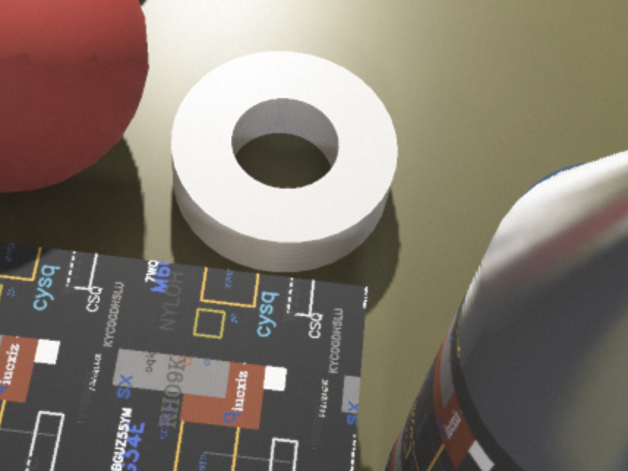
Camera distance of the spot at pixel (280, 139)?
~36cm.
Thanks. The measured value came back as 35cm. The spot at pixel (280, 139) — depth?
35cm.
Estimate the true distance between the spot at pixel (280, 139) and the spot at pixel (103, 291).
~9cm.
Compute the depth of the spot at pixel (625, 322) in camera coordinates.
~16cm.
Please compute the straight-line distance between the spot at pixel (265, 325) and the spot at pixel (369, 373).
~4cm.
